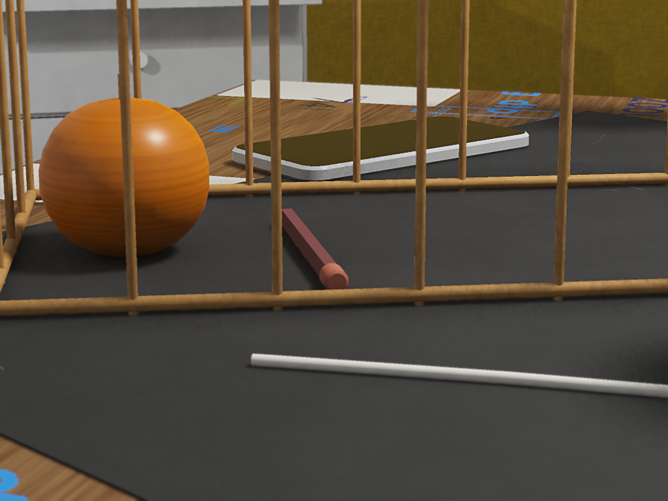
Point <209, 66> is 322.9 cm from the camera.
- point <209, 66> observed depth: 322.9 cm
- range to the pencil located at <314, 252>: 79 cm
